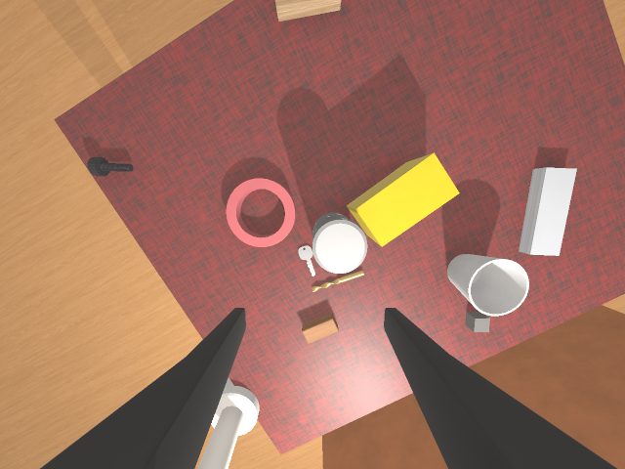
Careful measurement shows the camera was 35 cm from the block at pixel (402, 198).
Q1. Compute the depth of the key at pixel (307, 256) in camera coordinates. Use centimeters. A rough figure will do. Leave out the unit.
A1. 47

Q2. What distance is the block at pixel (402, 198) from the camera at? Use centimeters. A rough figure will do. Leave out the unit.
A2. 35

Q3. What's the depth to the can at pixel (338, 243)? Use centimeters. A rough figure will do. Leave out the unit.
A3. 33

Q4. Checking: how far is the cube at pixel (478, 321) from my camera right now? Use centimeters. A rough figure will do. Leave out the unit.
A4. 46

